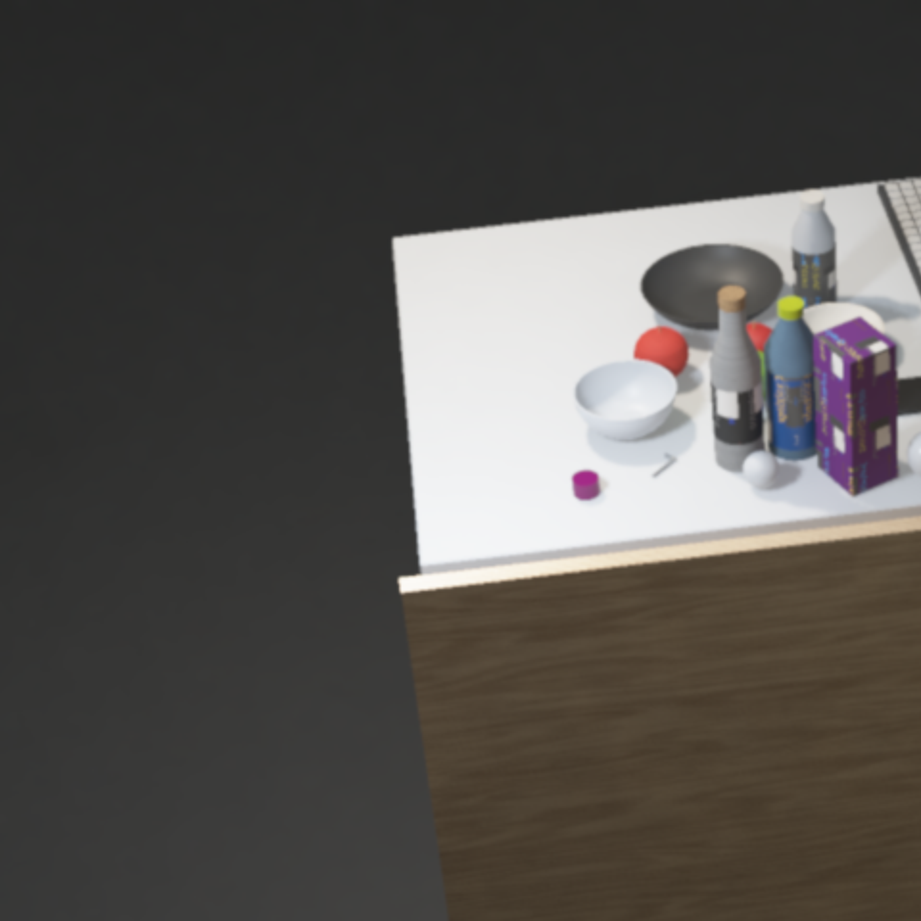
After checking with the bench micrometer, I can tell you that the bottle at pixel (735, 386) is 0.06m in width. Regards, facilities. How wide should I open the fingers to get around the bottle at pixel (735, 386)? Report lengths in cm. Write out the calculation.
Physical span = 6.0 cm (your figure)
Answer: 6.0 cm
